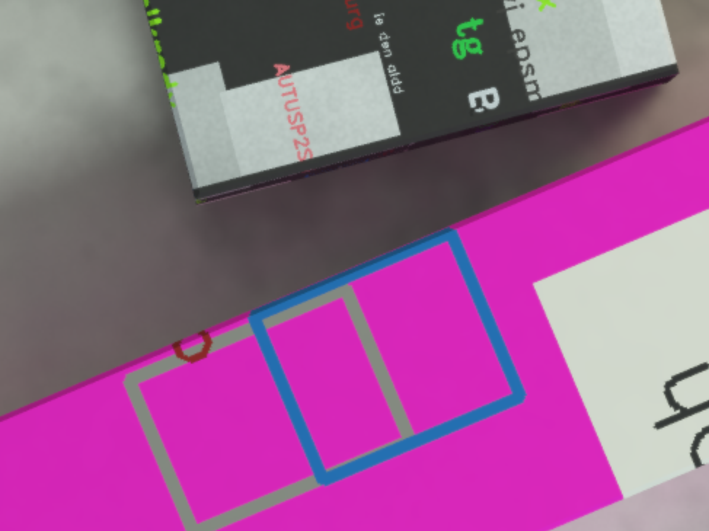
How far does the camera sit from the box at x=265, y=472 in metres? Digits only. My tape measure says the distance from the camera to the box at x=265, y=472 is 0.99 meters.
0.99
